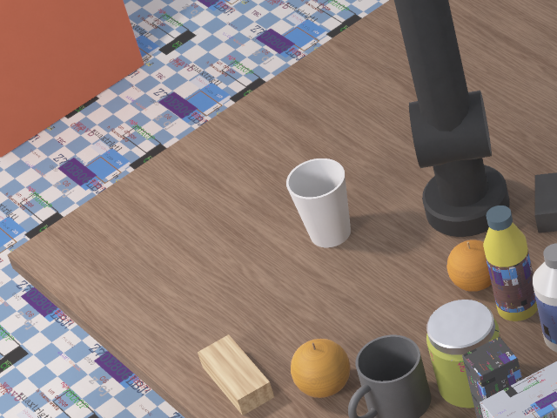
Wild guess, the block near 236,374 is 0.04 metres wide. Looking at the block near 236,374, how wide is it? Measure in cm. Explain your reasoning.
Distance from the camera ≈ 287.3 cm
Endpoints: (219, 388), (251, 361)
Size in pixels = √((251 - 219)² + (388 - 361)²) = 42 px
Focal length ≈ 2330 px
Actual size = distance from the camera × size in pixels / focal length = 287.3 × 42 / 2330 = 5.2 cm
